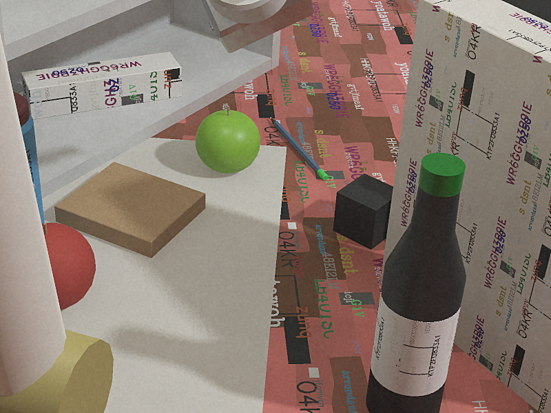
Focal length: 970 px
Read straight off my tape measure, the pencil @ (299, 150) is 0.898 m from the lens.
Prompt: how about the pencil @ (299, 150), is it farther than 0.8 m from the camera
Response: Yes.

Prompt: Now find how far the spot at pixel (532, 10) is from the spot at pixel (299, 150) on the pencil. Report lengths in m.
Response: 1.842 m.

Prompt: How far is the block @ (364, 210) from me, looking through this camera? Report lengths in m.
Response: 0.772 m.

